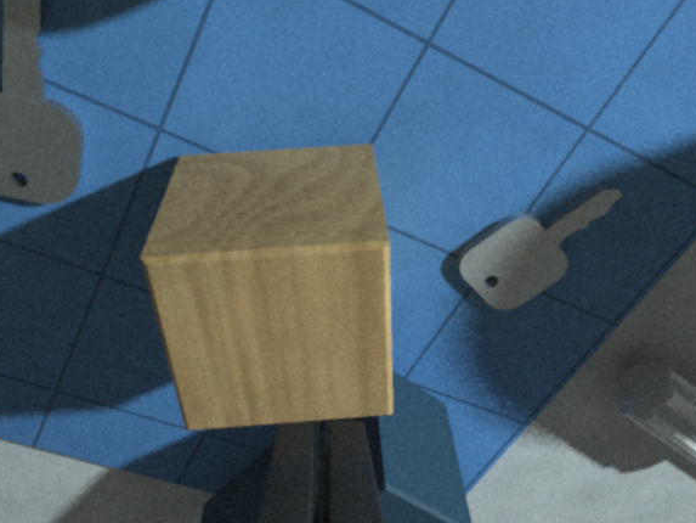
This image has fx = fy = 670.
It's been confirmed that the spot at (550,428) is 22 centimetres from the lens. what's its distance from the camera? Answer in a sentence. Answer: The camera is 22 centimetres from the spot at (550,428).
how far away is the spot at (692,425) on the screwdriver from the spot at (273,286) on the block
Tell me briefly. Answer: Straight line: 14.3 centimetres.
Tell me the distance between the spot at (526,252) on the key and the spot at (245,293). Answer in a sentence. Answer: It comes to 8.2 centimetres.
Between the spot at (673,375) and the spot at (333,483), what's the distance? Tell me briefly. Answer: 13.2 centimetres
